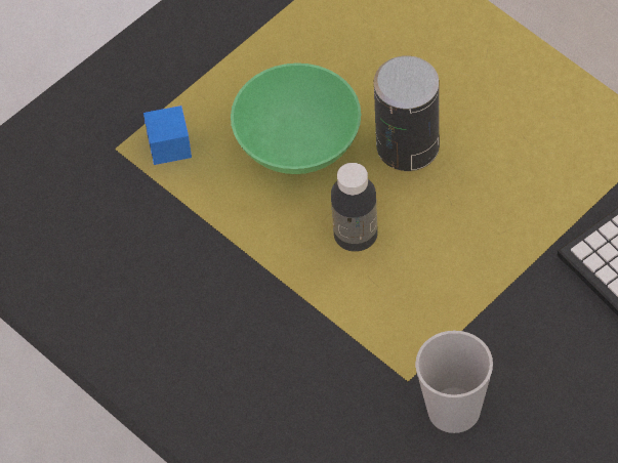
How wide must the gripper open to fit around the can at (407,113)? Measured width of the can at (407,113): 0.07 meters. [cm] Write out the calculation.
Physical span = 7.0 cm (as stated)
So the width is 7.0 cm.
